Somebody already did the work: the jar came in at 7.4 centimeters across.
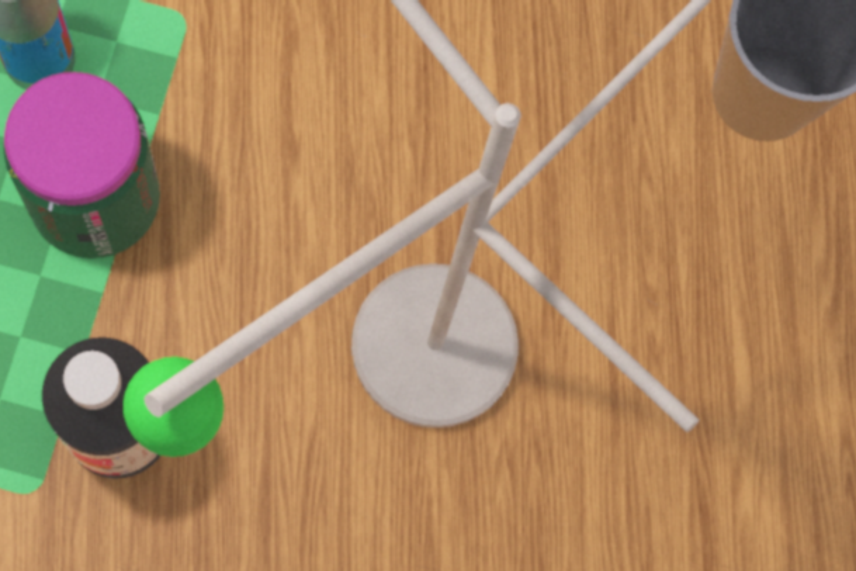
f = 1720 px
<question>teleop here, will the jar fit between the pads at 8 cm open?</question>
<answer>yes</answer>
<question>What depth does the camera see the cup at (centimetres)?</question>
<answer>83.9</answer>
